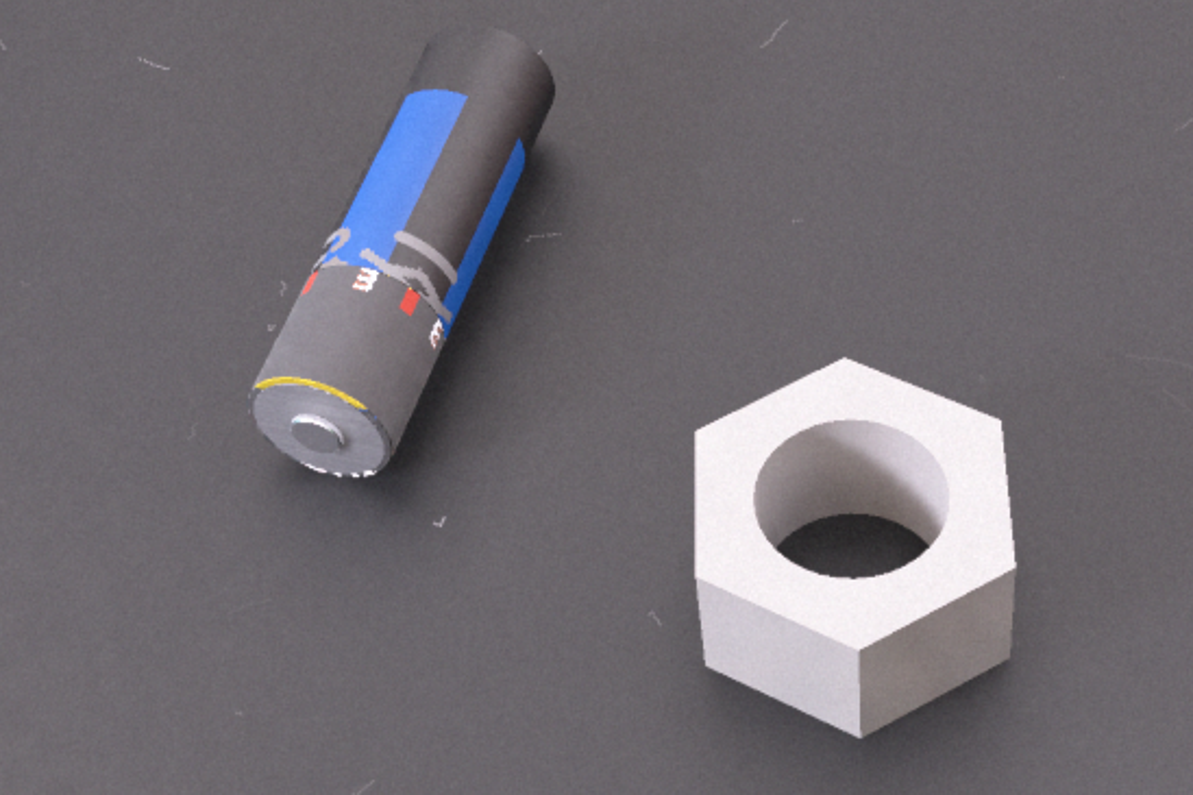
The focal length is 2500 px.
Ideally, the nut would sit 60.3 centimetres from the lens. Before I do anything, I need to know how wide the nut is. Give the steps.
Distance ≈ 30.4 cm
Edges: (697, 547), (1013, 547)
Size in the image = 1013 - 697 = 316 px
Actual size = distance · size in the image / focal length = 30.4 · 316 / 2500 = 3.8 cm
